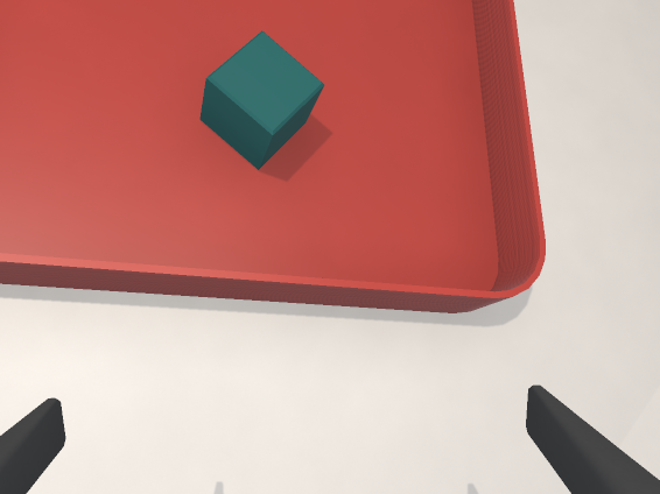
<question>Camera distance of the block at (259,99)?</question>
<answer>25.5 centimetres</answer>
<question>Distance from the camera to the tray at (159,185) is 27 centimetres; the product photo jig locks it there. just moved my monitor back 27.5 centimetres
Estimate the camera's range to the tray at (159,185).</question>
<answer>27 centimetres</answer>
